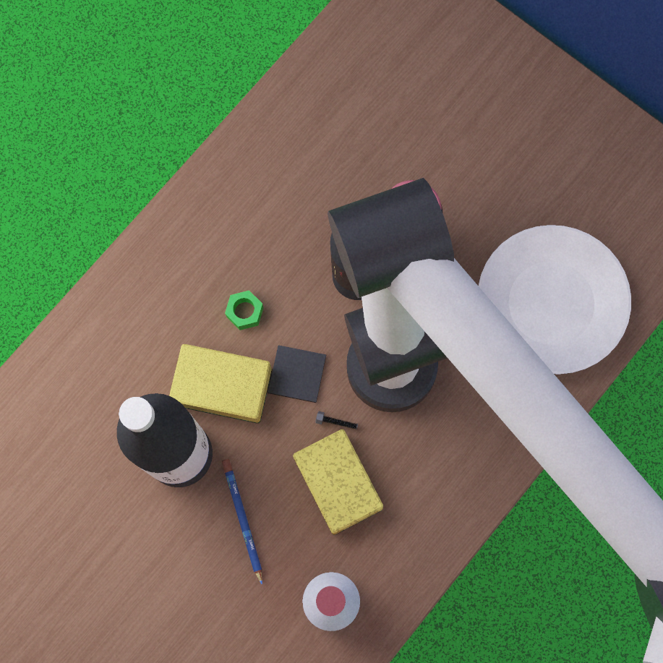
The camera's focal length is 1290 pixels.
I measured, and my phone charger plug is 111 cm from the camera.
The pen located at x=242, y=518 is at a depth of 144.2 cm.
